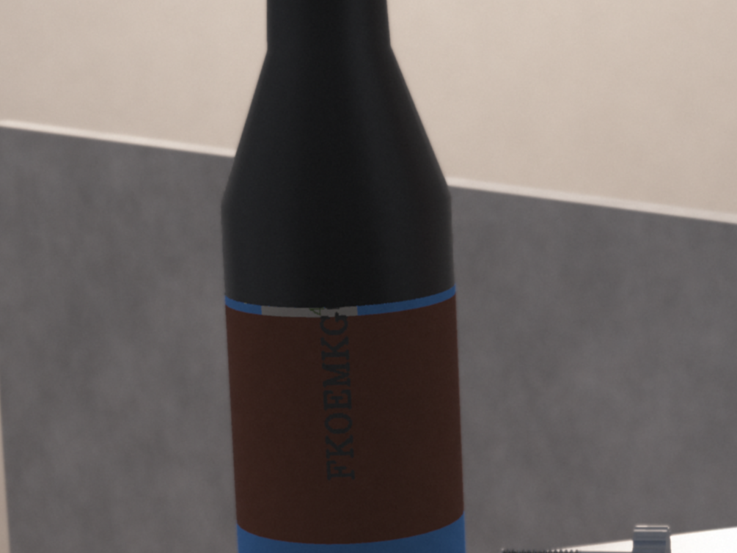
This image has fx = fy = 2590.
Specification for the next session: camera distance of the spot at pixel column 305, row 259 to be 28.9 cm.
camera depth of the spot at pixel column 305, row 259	64.3 cm
